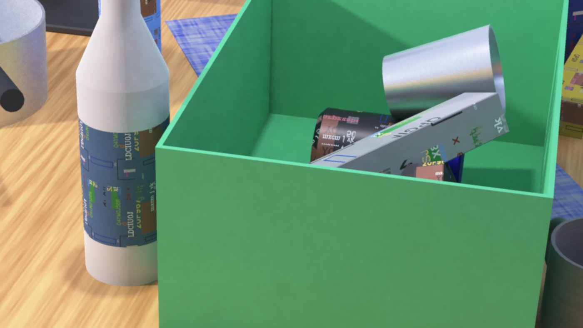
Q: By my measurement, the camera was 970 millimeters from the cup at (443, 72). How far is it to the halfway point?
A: 485 millimeters
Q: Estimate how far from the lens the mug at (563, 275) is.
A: 862 millimeters
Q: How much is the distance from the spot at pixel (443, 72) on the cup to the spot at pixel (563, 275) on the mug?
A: 185 millimeters
